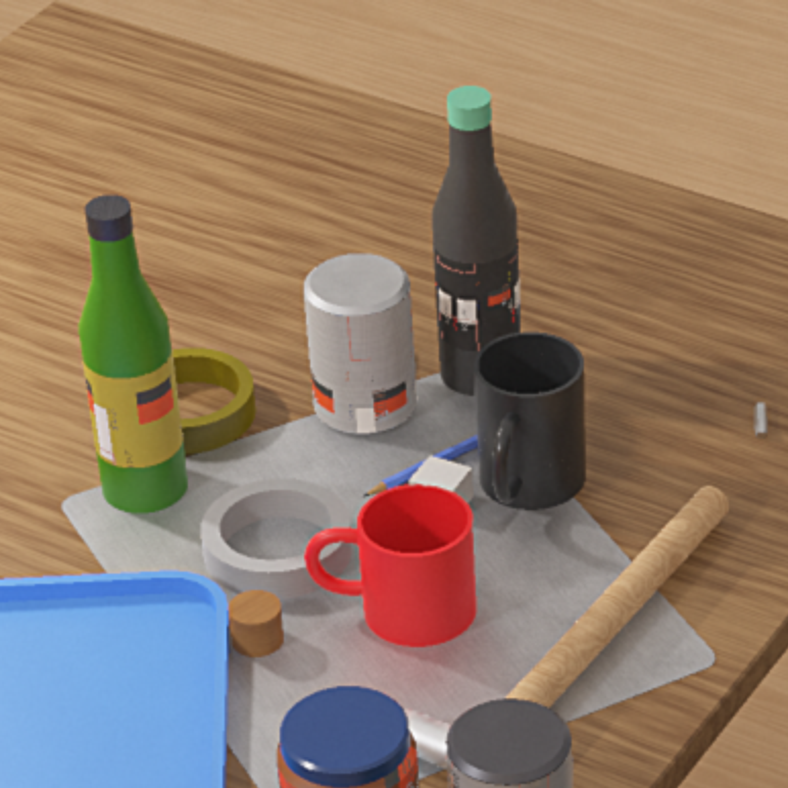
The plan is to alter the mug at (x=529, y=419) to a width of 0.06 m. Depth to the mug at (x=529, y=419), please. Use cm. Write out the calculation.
True span: about 7.4 cm
Opposite edges: (476, 423), (584, 418)
Span in pixels = sqrt((584 - 476)^2 + (423 - 418)^2) = 108 px
Focal length: about 3190 px
Distance from the camera = focal length * true span / span in pixels = 3190 * 7.4 / 108 = 218.6 cm
